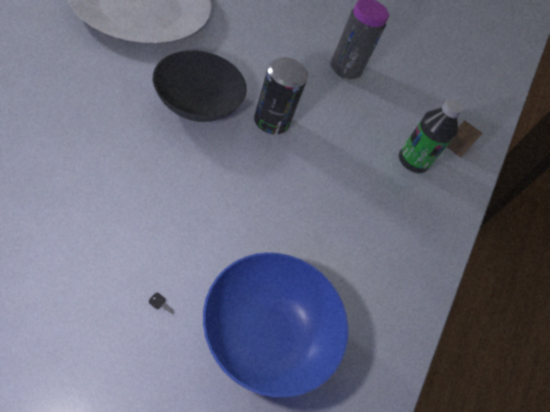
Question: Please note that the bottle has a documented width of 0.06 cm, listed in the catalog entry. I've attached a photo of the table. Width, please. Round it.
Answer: It looks closer to 0.06 meters, so I'd double-check that 0.06 cm.

